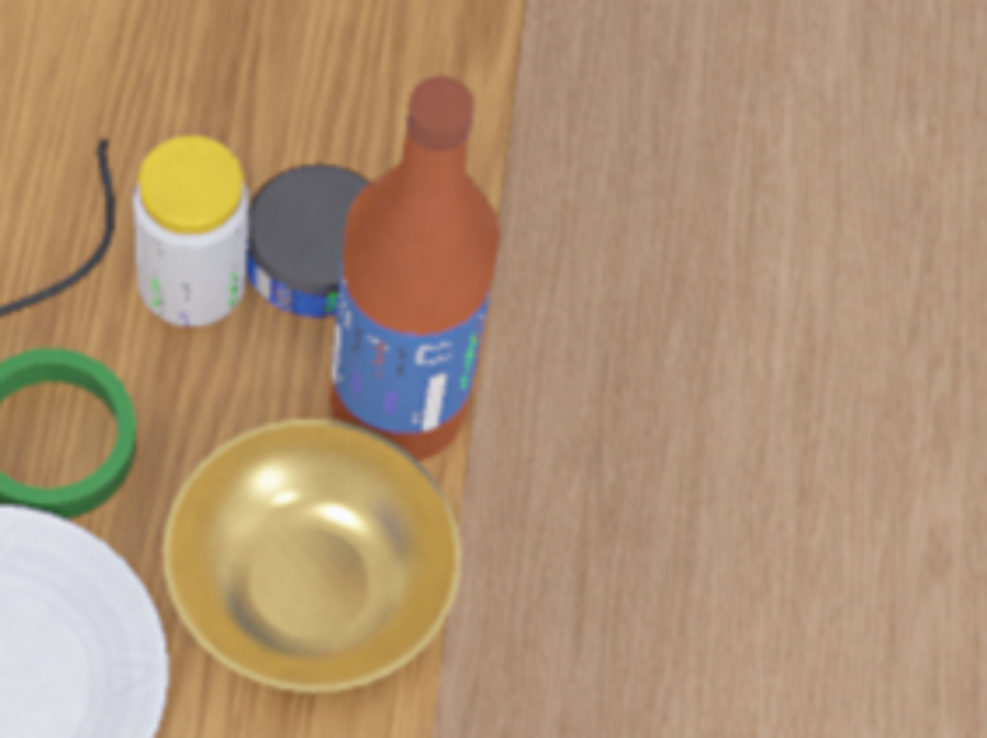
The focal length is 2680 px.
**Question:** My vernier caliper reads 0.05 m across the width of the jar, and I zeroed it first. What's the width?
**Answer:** 0.05 m.

